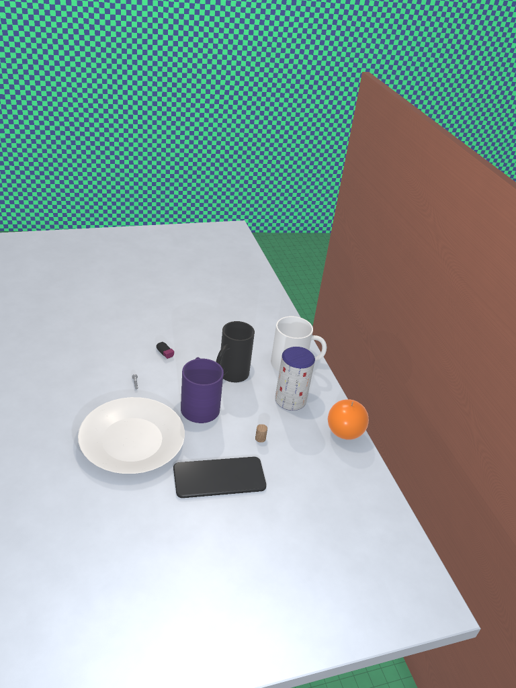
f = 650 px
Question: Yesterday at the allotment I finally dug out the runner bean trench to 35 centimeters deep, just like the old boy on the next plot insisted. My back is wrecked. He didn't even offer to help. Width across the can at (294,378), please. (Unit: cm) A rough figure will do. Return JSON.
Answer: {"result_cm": 6}

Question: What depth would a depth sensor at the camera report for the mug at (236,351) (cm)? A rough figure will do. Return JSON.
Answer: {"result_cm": 134}

